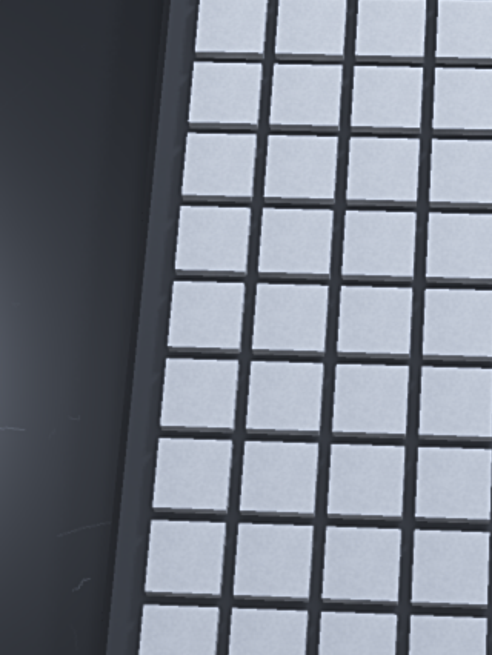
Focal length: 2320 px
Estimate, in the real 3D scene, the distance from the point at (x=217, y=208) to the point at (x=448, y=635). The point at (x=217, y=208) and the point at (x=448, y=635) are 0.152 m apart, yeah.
0.152 m

